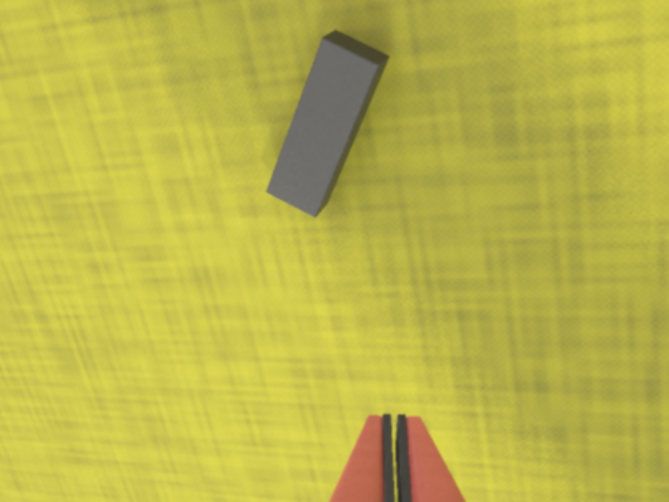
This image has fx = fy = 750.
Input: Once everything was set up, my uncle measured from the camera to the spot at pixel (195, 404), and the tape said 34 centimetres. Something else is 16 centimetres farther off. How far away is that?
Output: 50 centimetres
